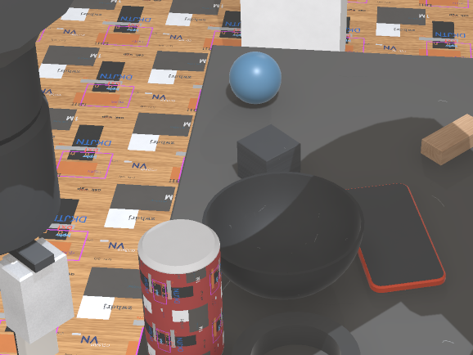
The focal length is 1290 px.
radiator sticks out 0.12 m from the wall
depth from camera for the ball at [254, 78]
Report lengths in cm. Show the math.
True size ≈ 5.5 cm
Edge pixels: (229, 77), (281, 77)
Apparent size = 281 − 229 = 52 px
Depth = focal length × true size ÷ apparent size = 1290 × 5.5 ÷ 52 = 136.4 cm
